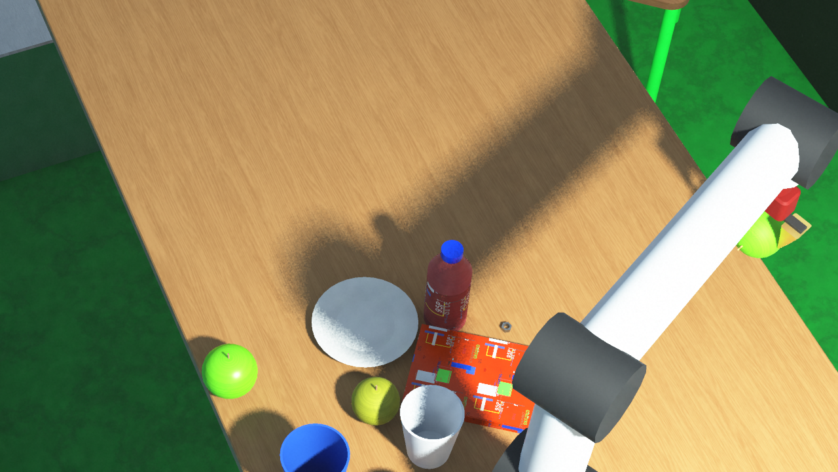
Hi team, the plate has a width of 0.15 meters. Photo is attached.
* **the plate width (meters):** 0.15
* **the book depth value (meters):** 2.33
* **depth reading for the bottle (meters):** 2.3
